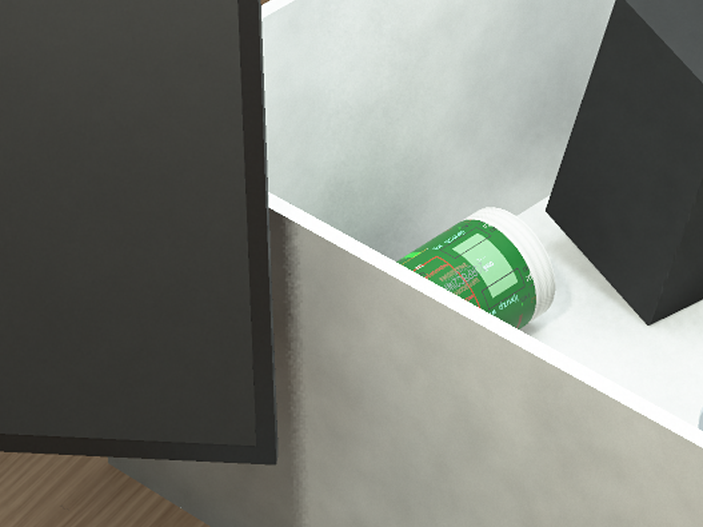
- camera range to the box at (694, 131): 231 cm.
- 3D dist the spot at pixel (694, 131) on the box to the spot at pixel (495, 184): 19 cm.
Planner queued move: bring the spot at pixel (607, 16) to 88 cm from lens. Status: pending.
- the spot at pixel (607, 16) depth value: 248 cm.
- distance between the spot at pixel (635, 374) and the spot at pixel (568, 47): 20 cm.
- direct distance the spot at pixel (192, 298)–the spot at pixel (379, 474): 15 cm.
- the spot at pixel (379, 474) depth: 216 cm.
